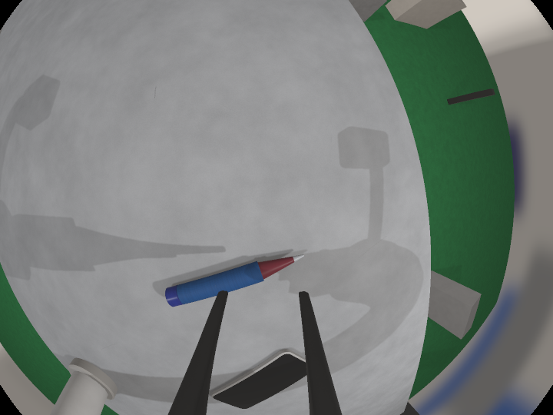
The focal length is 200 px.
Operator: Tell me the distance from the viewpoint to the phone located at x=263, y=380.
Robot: 19.6 cm
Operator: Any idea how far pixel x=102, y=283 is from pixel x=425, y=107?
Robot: 178.9 cm
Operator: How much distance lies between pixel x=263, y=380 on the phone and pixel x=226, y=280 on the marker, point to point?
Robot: 16.8 cm
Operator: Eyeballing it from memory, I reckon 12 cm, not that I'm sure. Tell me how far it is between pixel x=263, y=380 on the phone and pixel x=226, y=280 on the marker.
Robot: 16.8 cm
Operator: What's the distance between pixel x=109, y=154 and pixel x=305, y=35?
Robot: 22.6 cm
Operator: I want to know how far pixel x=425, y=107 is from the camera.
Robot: 109.8 cm
